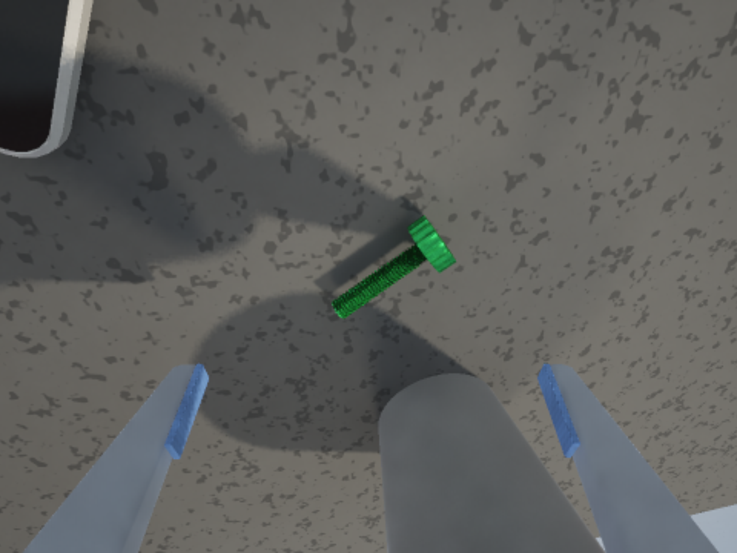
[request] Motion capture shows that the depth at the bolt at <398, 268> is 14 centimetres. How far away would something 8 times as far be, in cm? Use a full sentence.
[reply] Going by the figure you gave, it's 112 centimetres.
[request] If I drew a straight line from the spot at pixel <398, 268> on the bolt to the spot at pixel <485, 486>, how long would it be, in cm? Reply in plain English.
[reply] Straight-line distance, the spot at pixel <398, 268> on the bolt to the spot at pixel <485, 486>: 8.2 centimetres.
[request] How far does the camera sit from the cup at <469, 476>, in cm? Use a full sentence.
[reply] Measured from the camera, the cup at <469, 476> is 14.5 centimetres away.
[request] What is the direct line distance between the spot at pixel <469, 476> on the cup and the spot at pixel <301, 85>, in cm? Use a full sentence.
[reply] Measured point to point, the spot at pixel <469, 476> on the cup and the spot at pixel <301, 85> are 14 centimetres apart.
